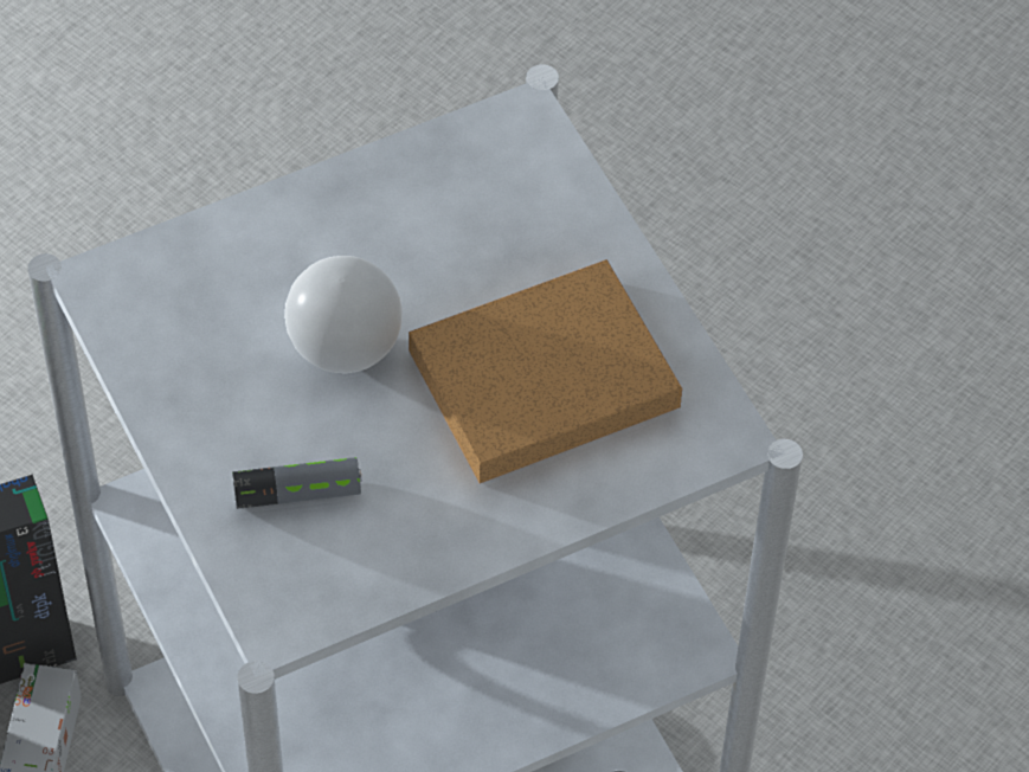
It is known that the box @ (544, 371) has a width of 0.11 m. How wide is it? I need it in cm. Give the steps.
True size ≈ 11.0 cm (your figure)
Answer: 11.0 cm
